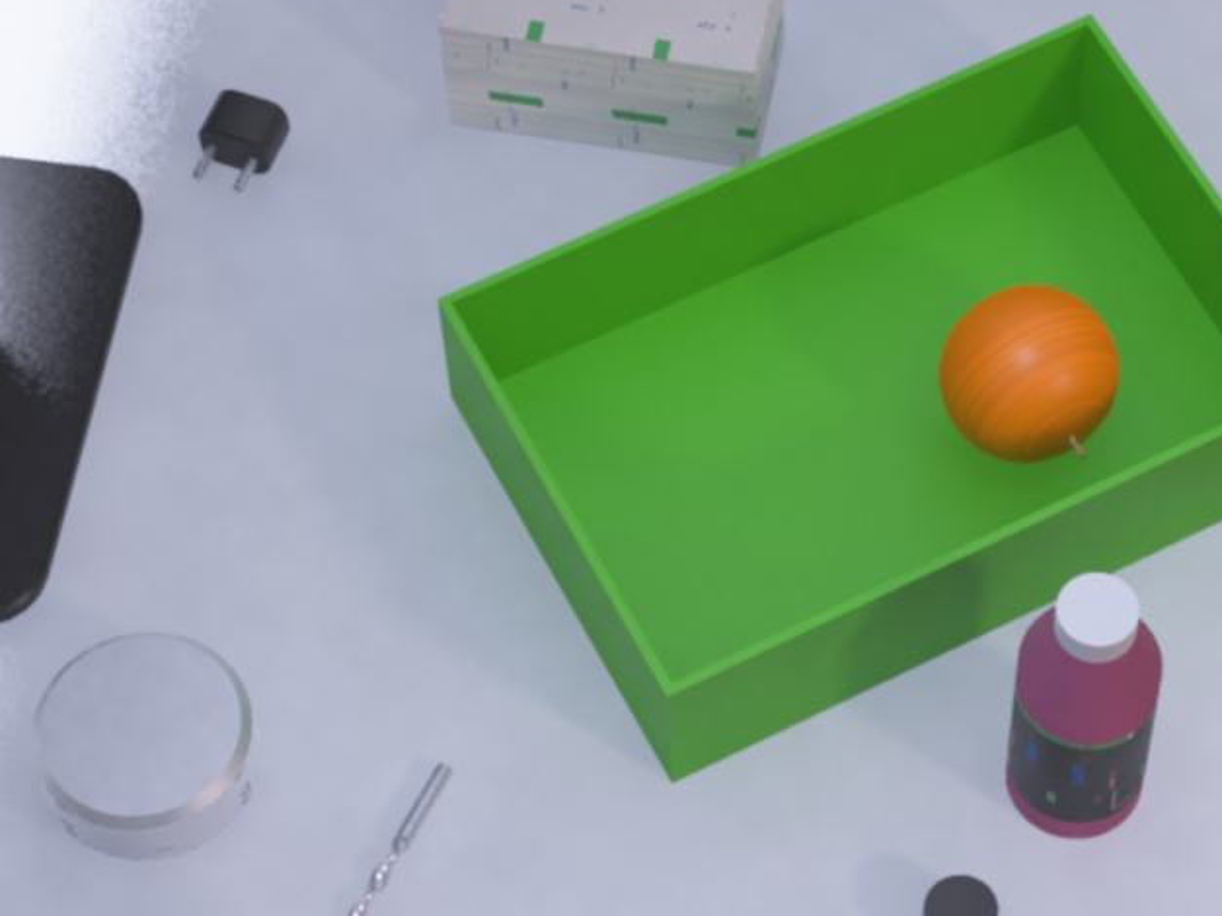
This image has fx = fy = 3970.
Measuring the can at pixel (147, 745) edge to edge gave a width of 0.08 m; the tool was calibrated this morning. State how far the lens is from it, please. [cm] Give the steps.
Real span = 8.0 cm (from the question)
Endpoints: (42, 781), (252, 710)
Span in pixels = √((252 - 42)² + (781 - 710)²) = 222 px
Distance from the camera = focal length × real span / span in pixels = 3970 × 8.0 / 222 = 143.1 cm
